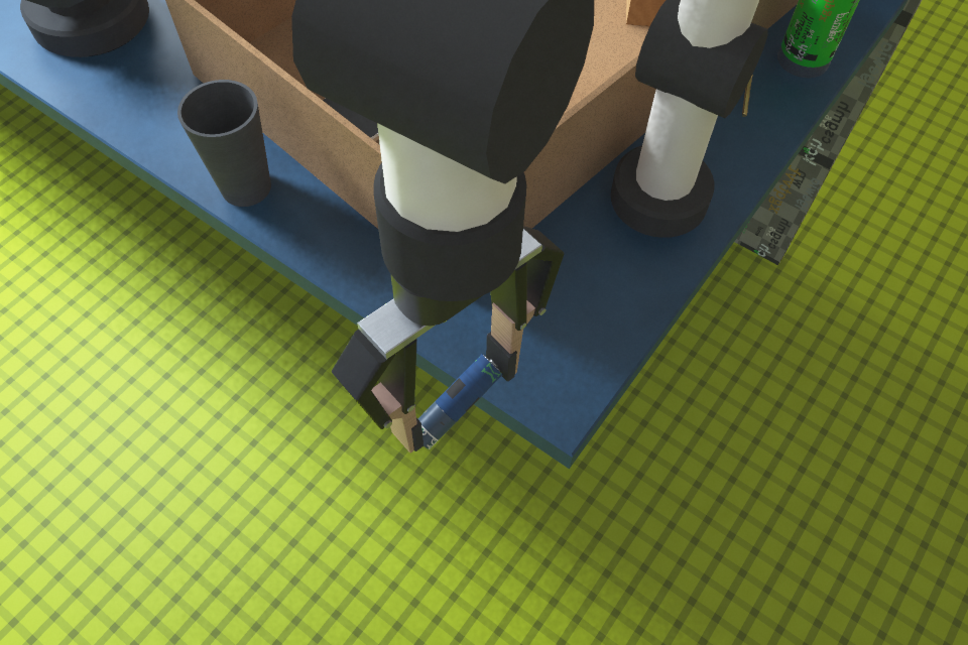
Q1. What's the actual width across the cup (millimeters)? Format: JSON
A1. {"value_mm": 60}

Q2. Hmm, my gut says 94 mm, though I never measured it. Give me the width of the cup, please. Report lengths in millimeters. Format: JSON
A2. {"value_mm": 60}

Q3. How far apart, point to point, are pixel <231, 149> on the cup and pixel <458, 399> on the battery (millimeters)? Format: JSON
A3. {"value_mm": 366}

